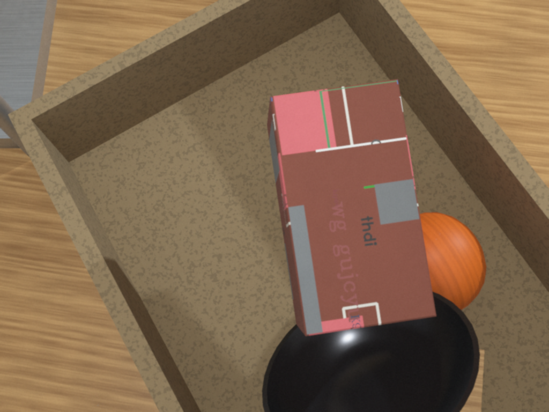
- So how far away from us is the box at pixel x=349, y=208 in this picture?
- 0.365m
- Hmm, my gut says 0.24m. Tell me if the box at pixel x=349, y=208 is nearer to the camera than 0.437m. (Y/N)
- Y
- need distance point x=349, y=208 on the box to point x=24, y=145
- 0.226m
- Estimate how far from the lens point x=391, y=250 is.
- 0.364m
